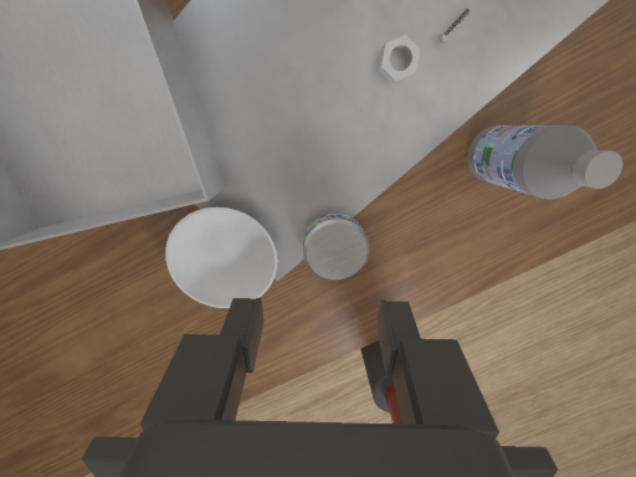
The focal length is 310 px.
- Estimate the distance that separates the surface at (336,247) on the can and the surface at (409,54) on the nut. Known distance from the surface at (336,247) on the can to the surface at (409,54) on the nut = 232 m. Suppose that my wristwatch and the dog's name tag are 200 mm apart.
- 232 m can't be right. It looks like about 232 mm.
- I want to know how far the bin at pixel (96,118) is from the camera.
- 361 mm
